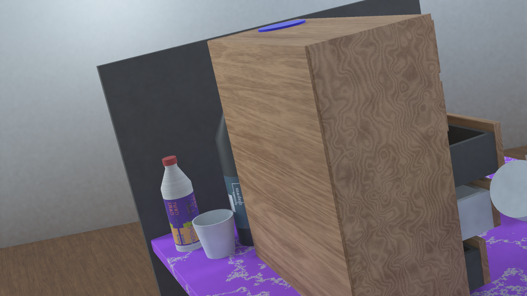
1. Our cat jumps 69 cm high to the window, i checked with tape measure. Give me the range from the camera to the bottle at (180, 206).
136.3 cm
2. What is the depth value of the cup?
129.7 cm
